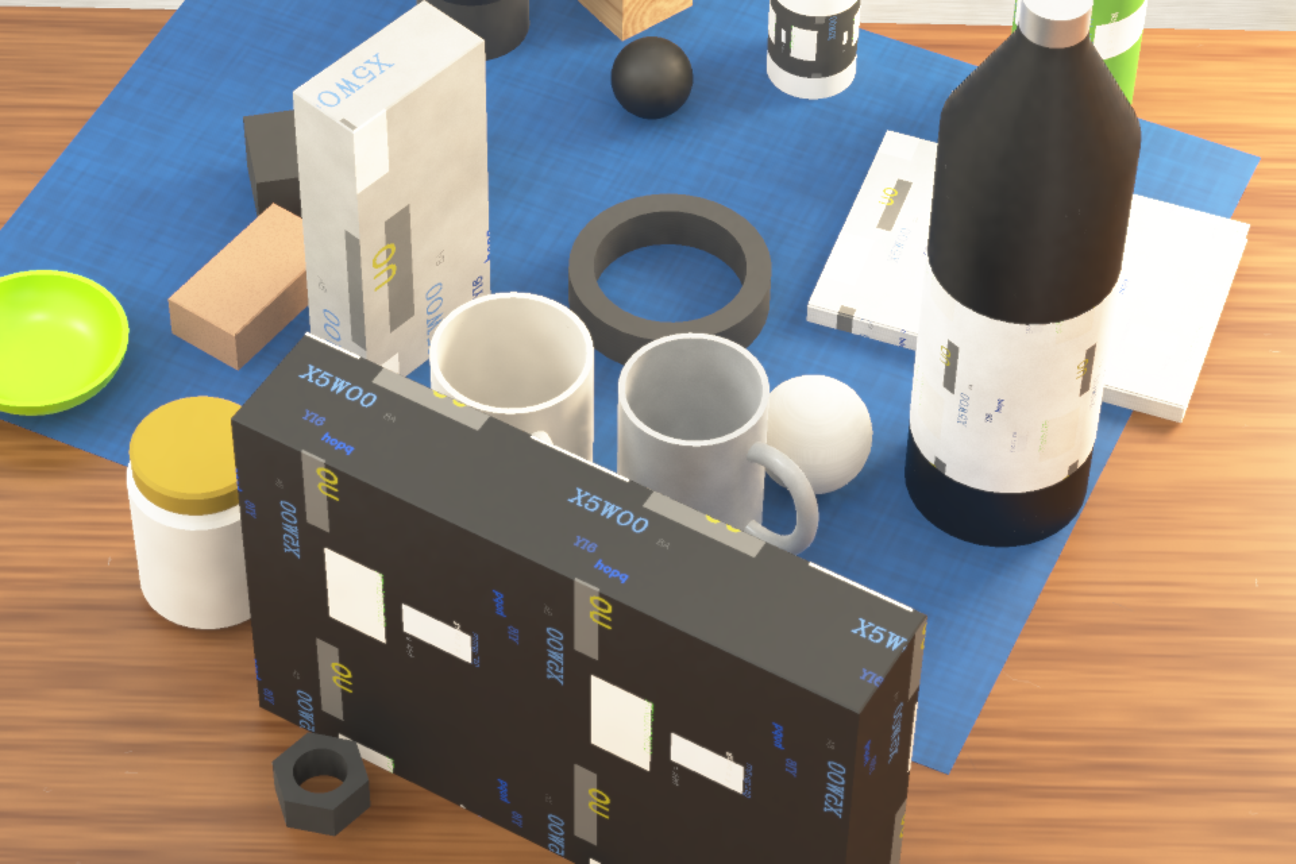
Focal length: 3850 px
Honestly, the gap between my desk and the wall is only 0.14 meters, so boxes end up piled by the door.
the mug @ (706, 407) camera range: 1.8 meters
